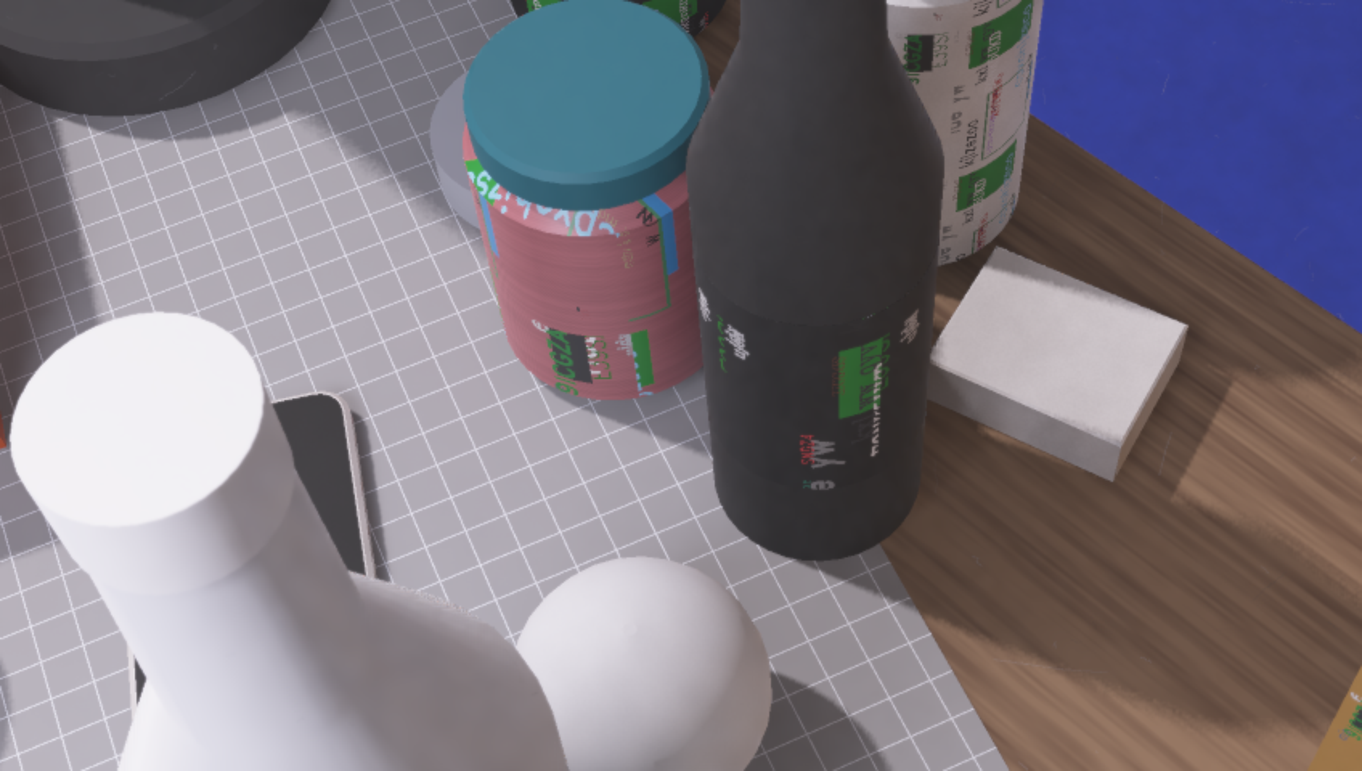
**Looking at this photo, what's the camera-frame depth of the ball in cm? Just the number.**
47

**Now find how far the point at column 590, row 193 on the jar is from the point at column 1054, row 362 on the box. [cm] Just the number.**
15

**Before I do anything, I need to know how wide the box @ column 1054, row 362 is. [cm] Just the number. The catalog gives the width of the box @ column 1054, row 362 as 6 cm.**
6

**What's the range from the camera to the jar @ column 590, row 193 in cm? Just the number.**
49

